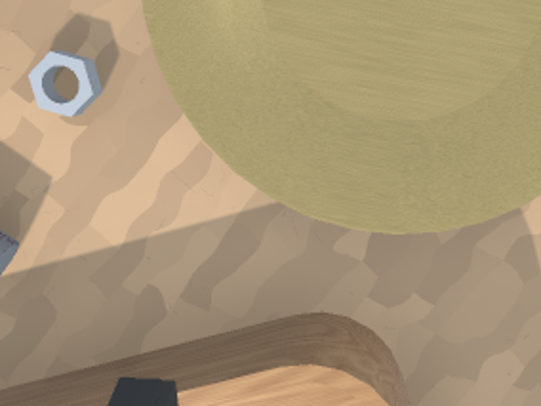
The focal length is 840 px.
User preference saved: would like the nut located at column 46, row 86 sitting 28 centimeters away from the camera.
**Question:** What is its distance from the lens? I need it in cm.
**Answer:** 38.7

